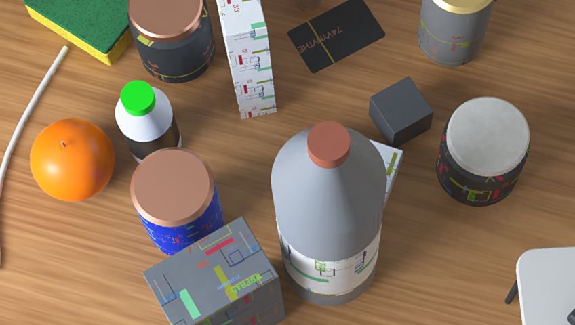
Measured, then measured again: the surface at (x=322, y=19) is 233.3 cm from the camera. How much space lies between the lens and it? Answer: 233.3 cm
